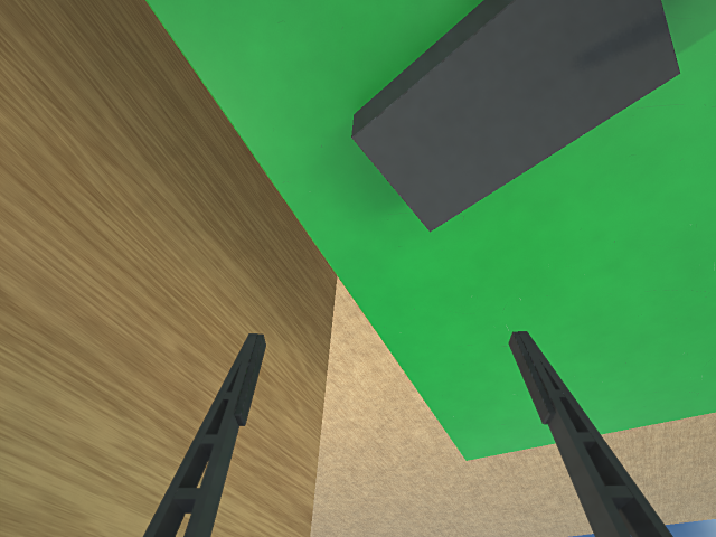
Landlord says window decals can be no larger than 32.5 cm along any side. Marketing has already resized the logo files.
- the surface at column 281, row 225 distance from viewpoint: 103.6 cm
